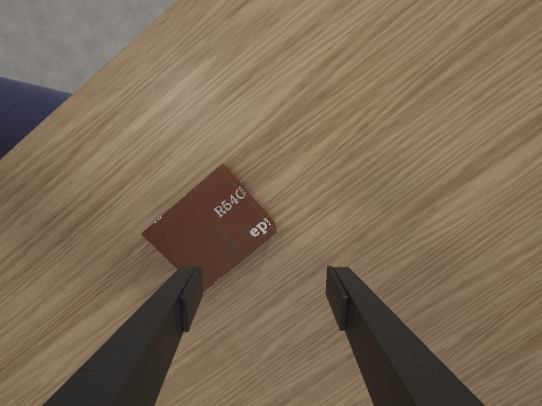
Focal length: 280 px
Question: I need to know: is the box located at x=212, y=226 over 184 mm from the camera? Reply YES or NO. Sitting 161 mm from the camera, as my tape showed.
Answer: NO

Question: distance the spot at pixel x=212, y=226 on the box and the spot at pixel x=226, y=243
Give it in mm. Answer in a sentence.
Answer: The vector from the spot at pixel x=212, y=226 on the box to the spot at pixel x=226, y=243 has a length of 13 mm.

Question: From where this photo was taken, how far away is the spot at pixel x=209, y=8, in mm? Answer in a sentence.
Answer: The spot at pixel x=209, y=8 is at a depth of 155 mm.

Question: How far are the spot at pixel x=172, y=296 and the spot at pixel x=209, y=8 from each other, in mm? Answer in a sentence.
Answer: The Euclidean distance from the spot at pixel x=172, y=296 to the spot at pixel x=209, y=8 measures 156 mm.

